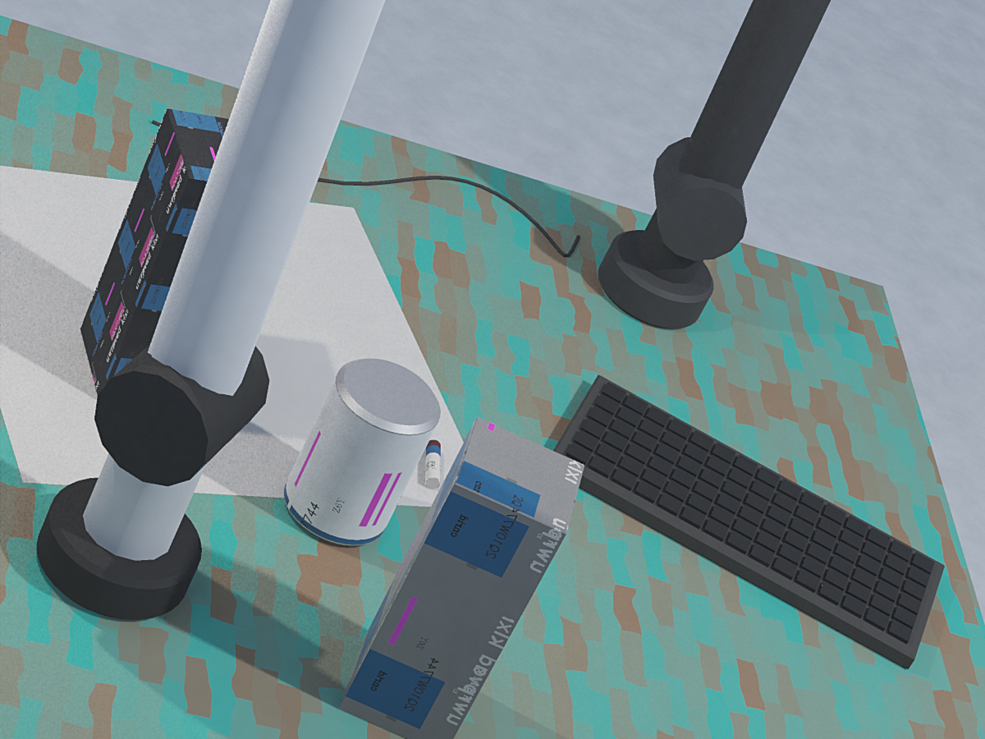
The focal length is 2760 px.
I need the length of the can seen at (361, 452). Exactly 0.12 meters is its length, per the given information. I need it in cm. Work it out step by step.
Real size ≈ 12.0 cm (given)
No estimate is needed, so the answer is 12.0 cm.
